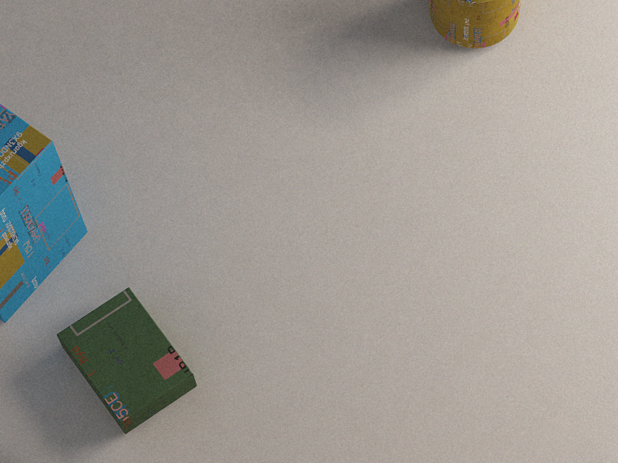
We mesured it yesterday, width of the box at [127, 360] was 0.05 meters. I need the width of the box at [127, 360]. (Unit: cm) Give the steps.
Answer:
Real size = 5.0 cm (given)
So the width is 5.0 cm.
